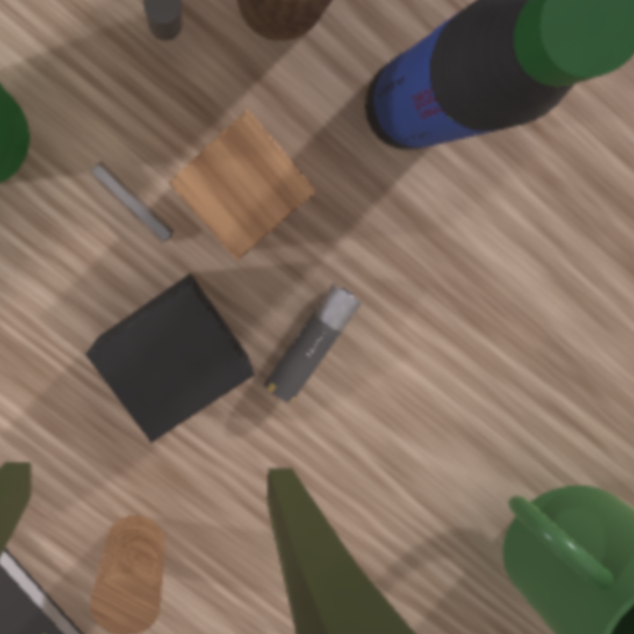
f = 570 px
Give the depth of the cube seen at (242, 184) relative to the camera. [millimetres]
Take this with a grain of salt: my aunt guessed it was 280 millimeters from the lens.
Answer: 246 millimeters
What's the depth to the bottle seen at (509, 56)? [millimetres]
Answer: 191 millimeters
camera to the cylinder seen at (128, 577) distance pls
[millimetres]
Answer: 266 millimeters
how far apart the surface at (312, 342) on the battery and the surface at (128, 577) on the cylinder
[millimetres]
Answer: 147 millimeters
